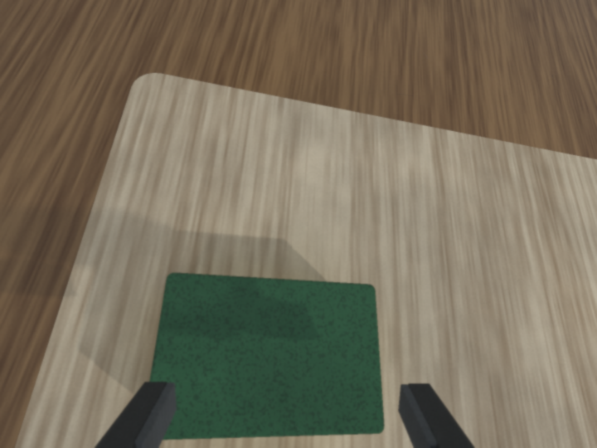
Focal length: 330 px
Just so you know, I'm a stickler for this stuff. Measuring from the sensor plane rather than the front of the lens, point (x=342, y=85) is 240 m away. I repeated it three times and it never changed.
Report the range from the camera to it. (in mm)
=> It looks closer to 238 mm, so I'd double-check that 240 m.
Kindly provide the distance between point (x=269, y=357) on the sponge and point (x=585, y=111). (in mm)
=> Around 337 mm
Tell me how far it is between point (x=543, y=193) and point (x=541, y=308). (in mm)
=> Around 86 mm
